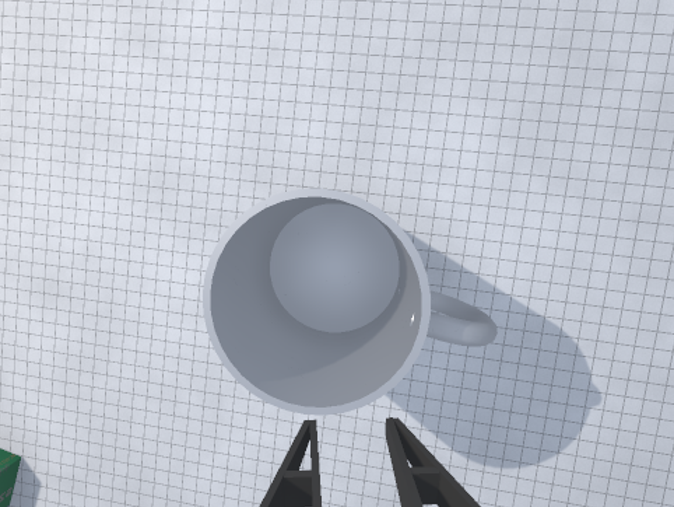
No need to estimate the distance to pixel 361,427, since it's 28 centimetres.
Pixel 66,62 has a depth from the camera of 27.1 centimetres.
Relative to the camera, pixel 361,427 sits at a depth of 28 centimetres.
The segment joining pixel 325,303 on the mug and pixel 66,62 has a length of 22.5 centimetres.
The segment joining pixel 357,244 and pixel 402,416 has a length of 10.9 centimetres.
